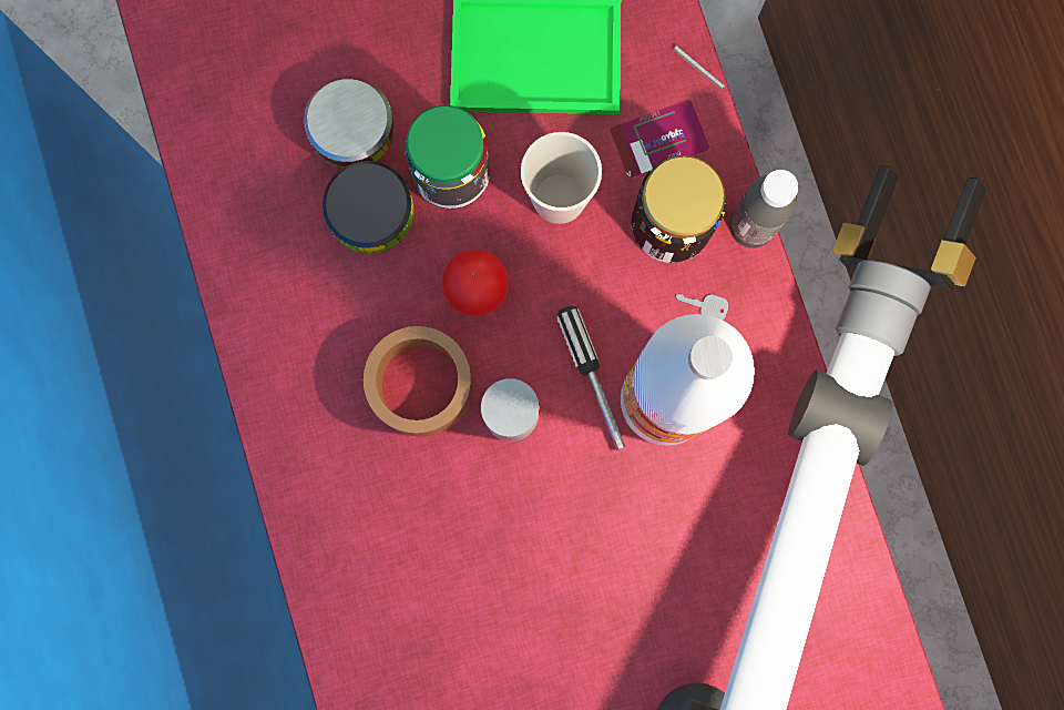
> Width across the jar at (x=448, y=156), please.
72 mm.
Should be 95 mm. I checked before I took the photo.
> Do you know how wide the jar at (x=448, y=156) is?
95 mm.
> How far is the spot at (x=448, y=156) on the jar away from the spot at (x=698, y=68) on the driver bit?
377 mm.
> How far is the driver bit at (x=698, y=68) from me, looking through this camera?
1642 mm.
